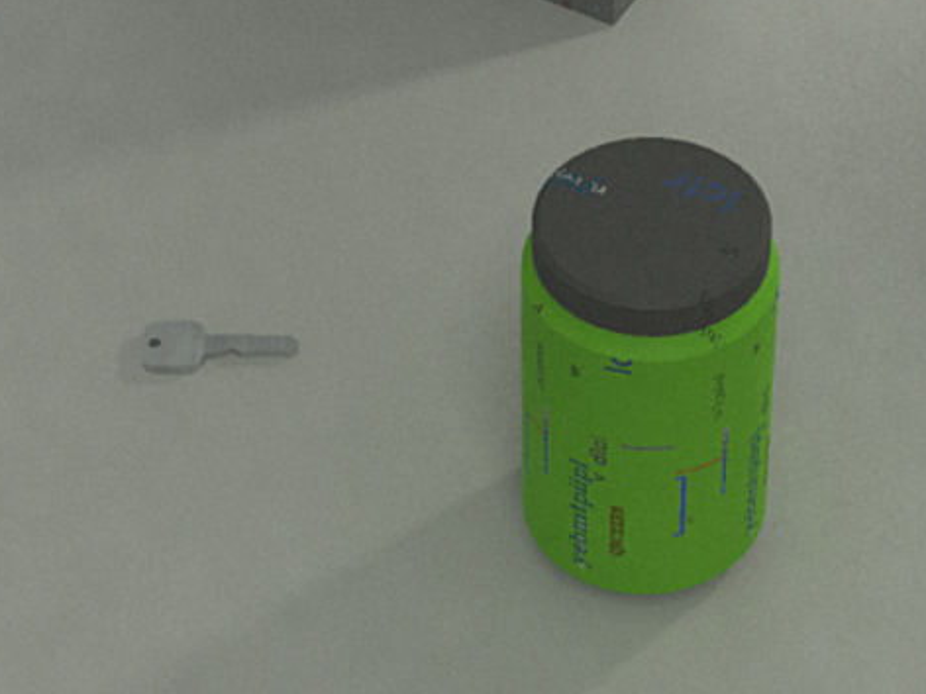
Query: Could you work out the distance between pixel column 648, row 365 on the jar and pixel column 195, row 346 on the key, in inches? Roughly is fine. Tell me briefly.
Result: Approximately 8 inches.
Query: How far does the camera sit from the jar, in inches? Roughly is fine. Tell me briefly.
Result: Roughly 43 inches from the viewpoint.
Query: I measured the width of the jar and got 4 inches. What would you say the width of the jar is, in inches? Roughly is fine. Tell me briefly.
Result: 4 inches, going by the figure you gave.
